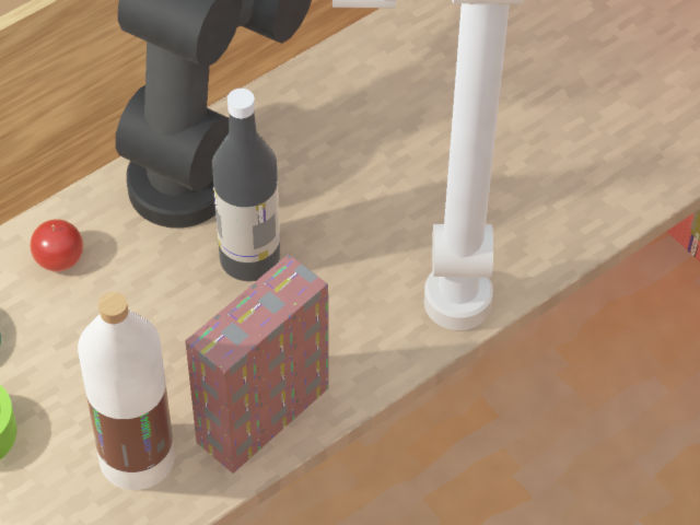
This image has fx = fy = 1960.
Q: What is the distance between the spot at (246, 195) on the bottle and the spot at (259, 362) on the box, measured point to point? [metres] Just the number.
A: 0.24
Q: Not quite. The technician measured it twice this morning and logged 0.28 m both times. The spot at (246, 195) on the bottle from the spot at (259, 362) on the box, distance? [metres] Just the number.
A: 0.28
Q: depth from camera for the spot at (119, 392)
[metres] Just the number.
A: 2.46
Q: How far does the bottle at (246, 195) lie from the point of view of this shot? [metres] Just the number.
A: 2.7
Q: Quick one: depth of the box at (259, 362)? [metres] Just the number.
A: 2.53
